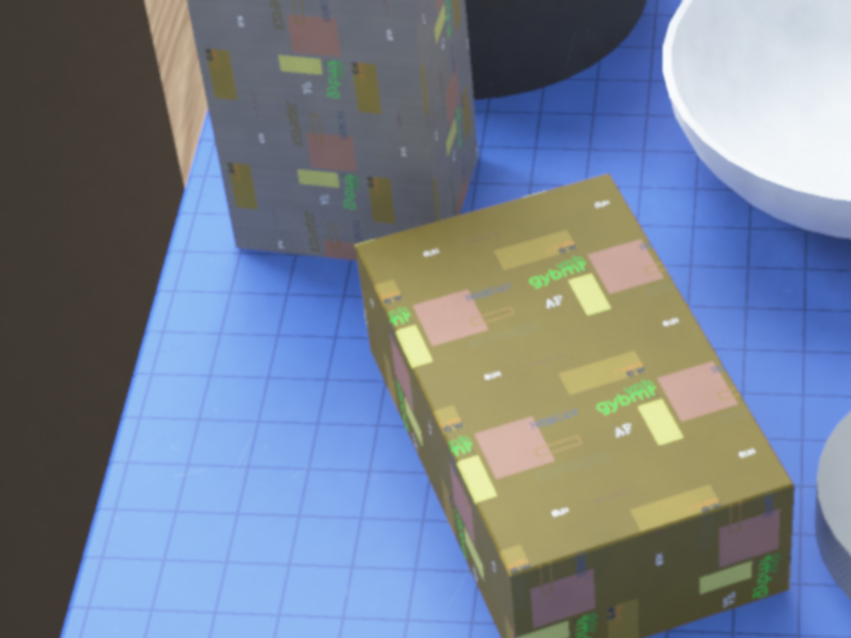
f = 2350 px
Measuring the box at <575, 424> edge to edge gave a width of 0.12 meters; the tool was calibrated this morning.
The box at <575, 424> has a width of 0.12 meters.
